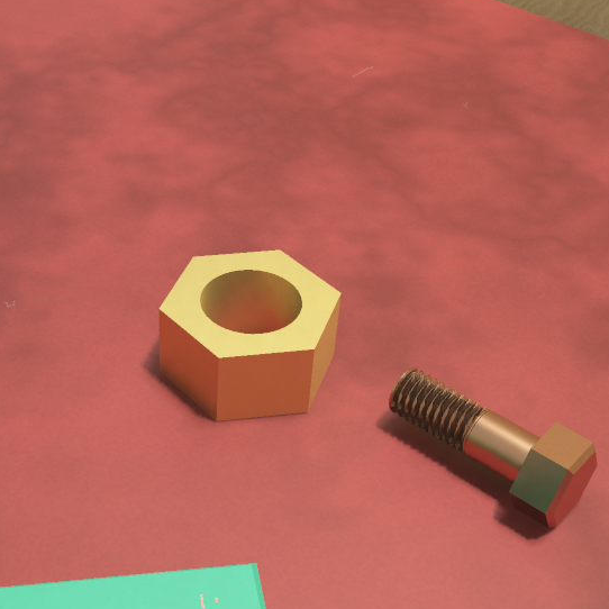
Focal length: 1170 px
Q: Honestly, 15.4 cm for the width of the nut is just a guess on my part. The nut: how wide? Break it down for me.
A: Depth: about 23.4 cm
Opposite edges: (160, 342), (337, 328)
Size in the image = sqrt((337 - 160)^2 + (342 - 328)^2) = 178 px
Real size = depth * size in the image / focal length = 23.4 * 178 / 1170 = 3.6 cm
